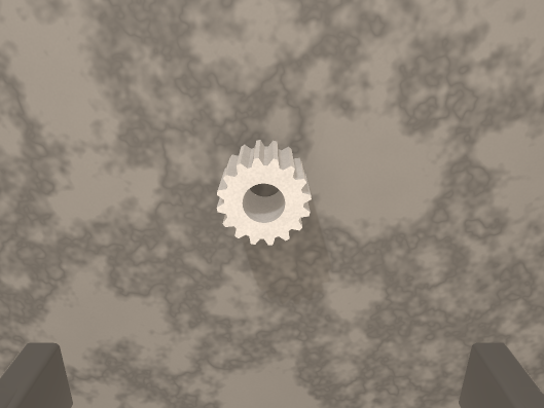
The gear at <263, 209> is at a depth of 13.8cm.
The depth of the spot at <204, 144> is 14.1cm.
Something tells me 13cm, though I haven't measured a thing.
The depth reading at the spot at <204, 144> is 14.1cm.
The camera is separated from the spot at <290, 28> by 12.6cm.
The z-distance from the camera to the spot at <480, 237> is 15.6cm.
